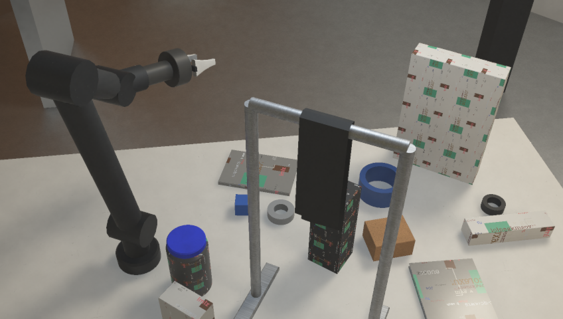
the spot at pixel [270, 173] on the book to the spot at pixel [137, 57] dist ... 1753 millimetres
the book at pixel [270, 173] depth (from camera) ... 1445 millimetres
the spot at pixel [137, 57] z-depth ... 2966 millimetres
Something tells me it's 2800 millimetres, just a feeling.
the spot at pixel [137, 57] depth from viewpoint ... 2966 millimetres
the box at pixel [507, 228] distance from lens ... 1284 millimetres
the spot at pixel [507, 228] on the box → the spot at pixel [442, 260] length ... 165 millimetres
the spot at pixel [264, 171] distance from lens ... 1449 millimetres
